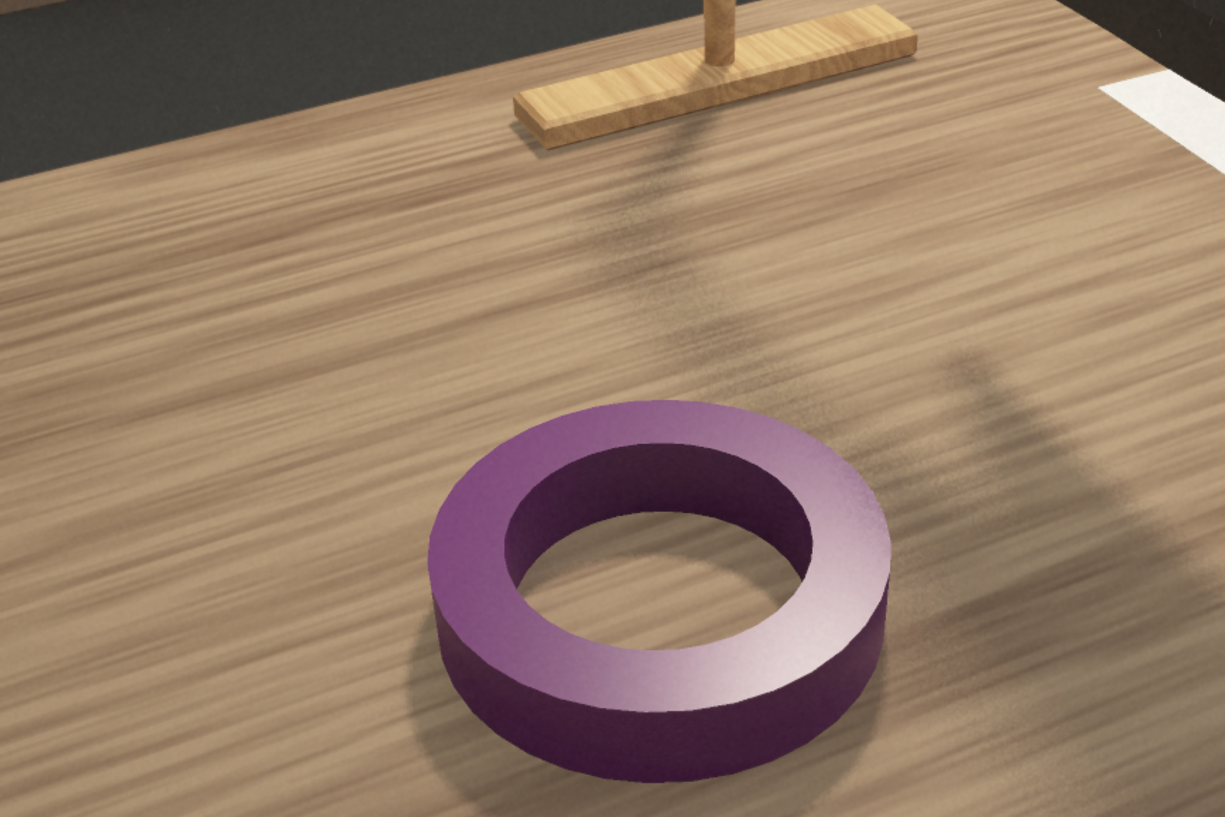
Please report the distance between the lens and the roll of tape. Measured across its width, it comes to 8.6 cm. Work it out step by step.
Physical size = 8.6 cm (given)
Opposite edges: (431, 591), (888, 591)
Apparent size = 888 − 431 = 457 px
Focal length ≈ 1670 px
Depth = focal length × physical size ÷ apparent size = 1670 × 8.6 ÷ 457 = 31.4 cm
